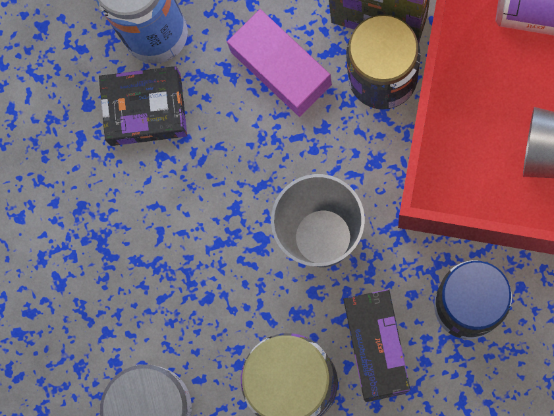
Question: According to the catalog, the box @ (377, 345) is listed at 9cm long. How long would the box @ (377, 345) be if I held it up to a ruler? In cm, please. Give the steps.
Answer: Physical size ≈ 9.0 cm (given)
So the length is 9.0 cm.
